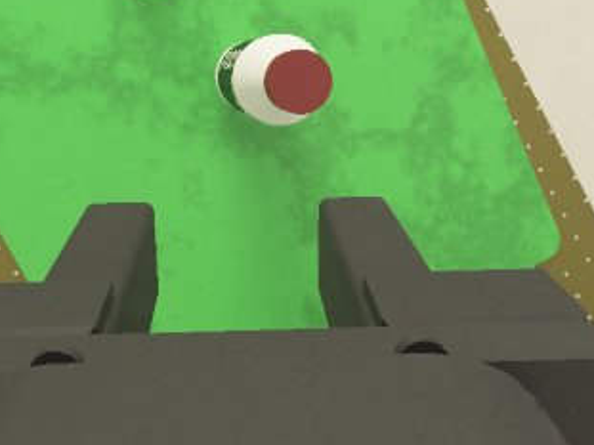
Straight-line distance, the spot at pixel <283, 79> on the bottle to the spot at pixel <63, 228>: 8.2 in.
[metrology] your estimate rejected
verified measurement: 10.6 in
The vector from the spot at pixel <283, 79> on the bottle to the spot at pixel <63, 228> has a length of 10.6 in.
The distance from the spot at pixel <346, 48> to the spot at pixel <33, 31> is 10.6 in.
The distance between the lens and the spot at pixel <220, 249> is 22.3 in.
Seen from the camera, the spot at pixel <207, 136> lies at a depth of 21.2 in.
